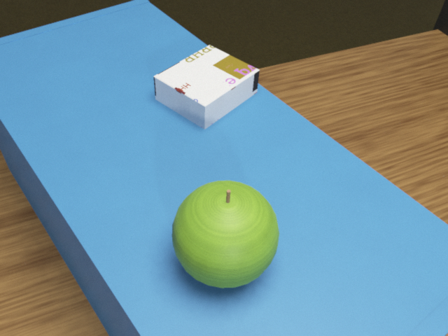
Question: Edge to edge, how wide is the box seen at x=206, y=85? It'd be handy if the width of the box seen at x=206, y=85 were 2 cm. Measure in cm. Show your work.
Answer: Depth ~ 45.1 cm
Edge pixels: (171, 108), (239, 60)
Size in the image = sqrt((239 - 171)**2 + (108 - 60)**2) = 83 px
Focal length ~ 440 px
True size = depth * size in the image / focal length = 45.1 * 83 / 440 = 8.5 cm
